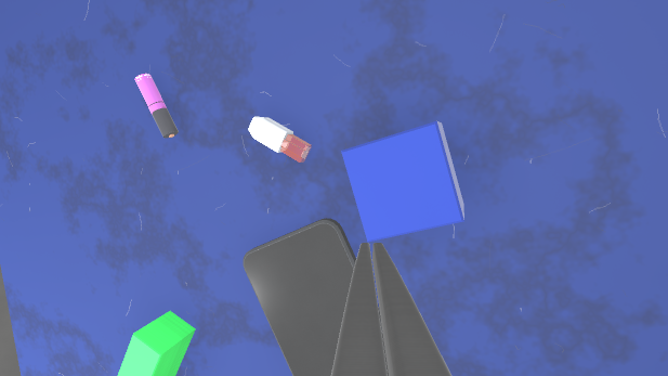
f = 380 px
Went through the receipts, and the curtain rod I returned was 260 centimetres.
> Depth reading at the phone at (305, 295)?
Maybe 24 centimetres.
